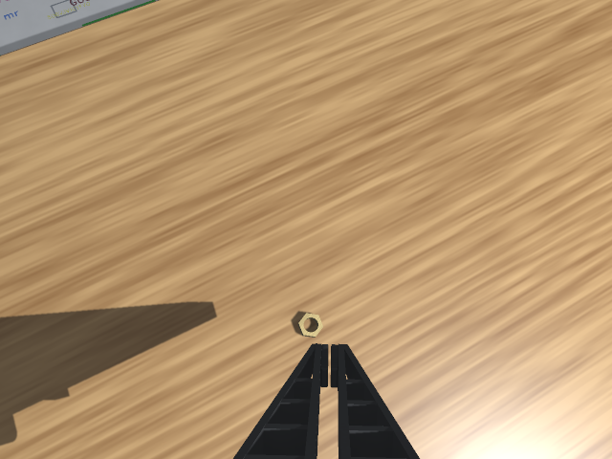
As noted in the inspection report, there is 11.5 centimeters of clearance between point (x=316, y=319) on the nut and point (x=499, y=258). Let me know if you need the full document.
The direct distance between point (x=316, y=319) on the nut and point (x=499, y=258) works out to 11.5 centimeters.
